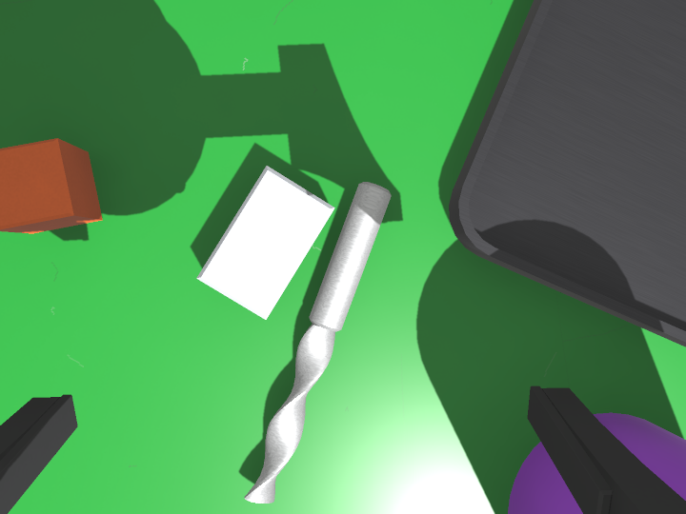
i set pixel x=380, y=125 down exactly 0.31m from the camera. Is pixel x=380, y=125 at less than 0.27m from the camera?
no
